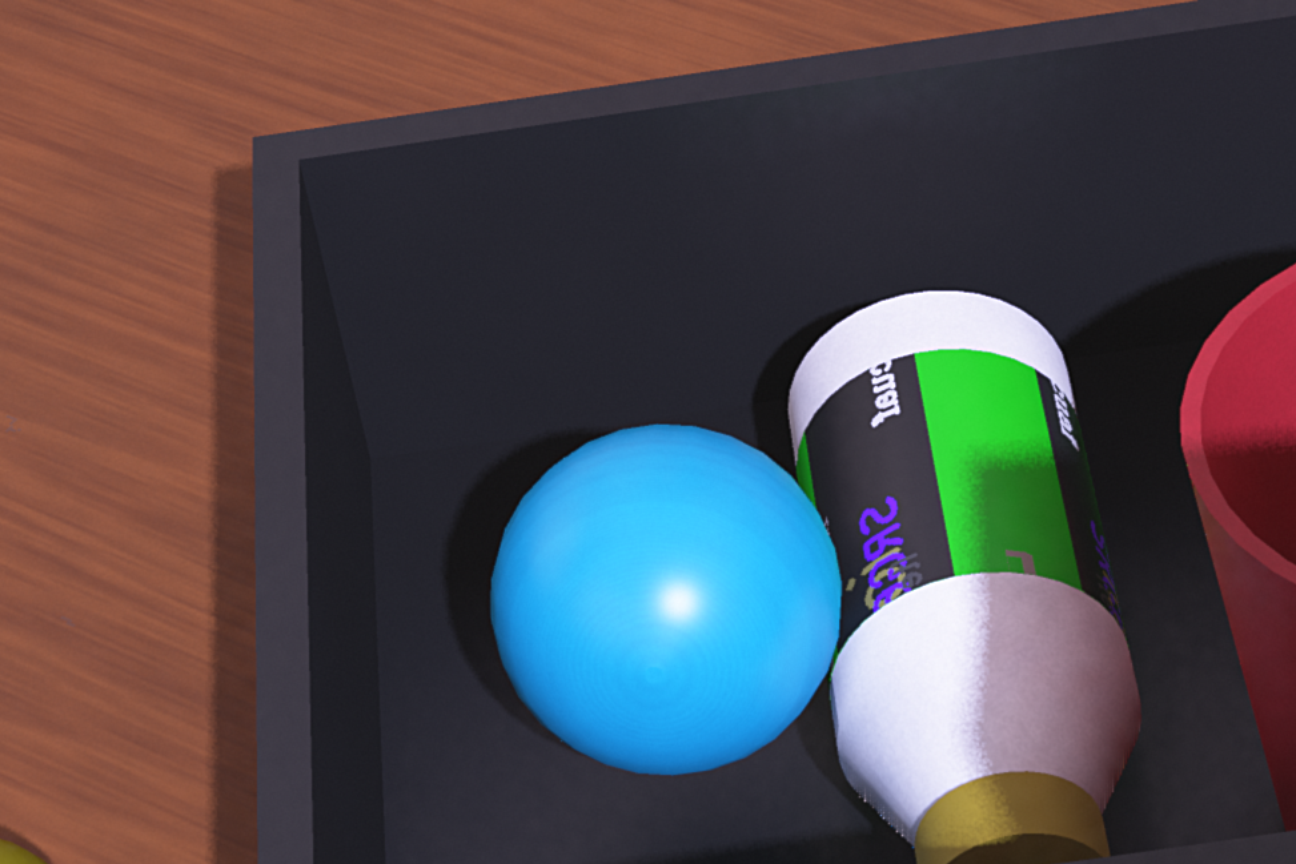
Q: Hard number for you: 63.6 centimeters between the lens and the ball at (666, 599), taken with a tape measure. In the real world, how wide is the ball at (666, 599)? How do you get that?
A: Distance = 63.6 cm (from the question)
Edge pixels: (491, 589), (839, 610)
Size in the image = sqrt((839 - 491)^2 + (610 - 589)^2) = 349 px
Focal length ≈ 4090 px
Physical size = distance * size in the image / focal length = 63.6 * 349 / 4090 = 5.4 cm
